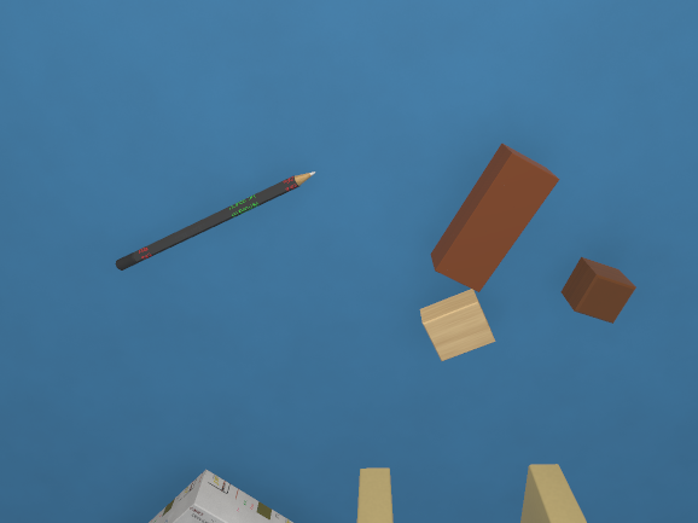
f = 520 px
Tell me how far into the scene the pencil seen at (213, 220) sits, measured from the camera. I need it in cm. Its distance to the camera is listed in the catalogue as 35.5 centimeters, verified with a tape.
35.5 centimeters
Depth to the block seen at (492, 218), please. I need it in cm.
~32.8 centimeters
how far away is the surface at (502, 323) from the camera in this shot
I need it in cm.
~39.2 centimeters
